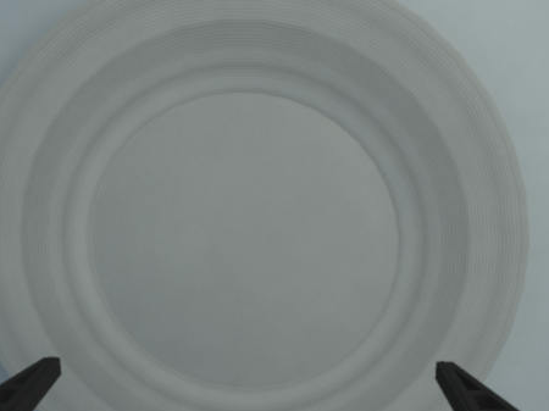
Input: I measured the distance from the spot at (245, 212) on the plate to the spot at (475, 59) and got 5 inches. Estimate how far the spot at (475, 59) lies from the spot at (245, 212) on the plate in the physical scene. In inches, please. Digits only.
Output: 5
